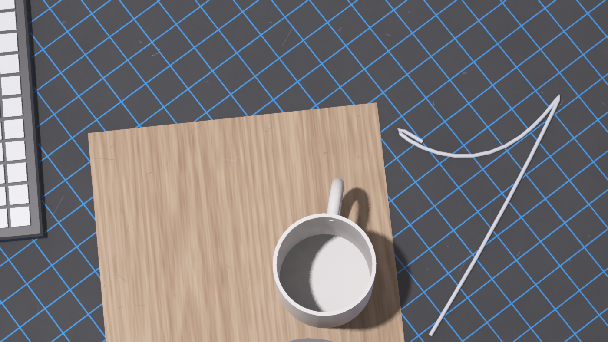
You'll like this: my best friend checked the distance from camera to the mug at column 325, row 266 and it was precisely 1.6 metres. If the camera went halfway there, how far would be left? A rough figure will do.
0.8 metres
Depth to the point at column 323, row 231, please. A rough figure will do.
Approximately 1.6 metres
